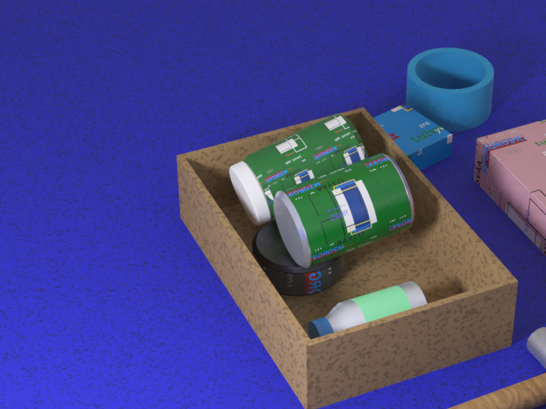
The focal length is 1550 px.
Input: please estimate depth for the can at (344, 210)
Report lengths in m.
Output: Roughly 1.37 m.
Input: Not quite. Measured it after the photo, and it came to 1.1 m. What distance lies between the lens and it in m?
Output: It's 1.1 m away.
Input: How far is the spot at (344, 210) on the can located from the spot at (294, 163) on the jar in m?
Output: I get 0.08 m.
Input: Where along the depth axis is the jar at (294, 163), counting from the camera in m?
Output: That's 1.17 m.
